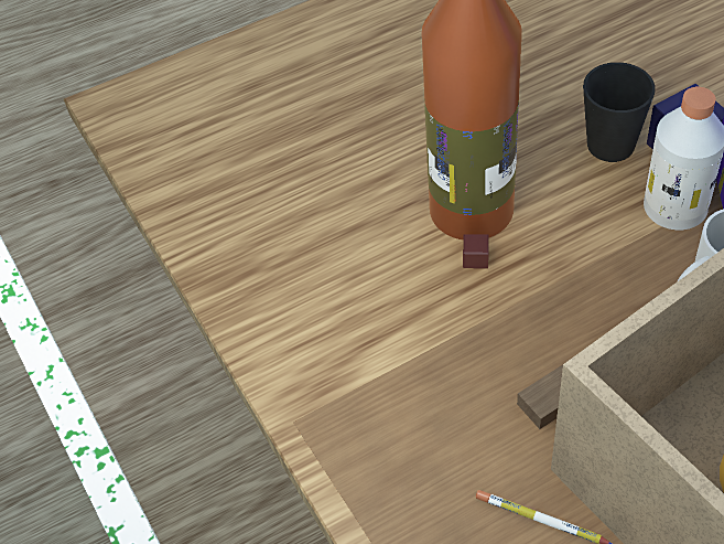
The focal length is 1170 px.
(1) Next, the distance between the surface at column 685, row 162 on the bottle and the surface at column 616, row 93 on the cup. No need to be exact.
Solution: roughly 6 in
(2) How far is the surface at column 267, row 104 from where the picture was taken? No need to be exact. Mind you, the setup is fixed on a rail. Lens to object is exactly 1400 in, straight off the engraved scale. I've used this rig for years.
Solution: It looks closer to 52 in, so I'd double-check that 1400 in.
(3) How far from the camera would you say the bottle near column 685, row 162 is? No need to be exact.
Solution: roughly 43 in
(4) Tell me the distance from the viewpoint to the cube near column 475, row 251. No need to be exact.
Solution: roughly 45 in
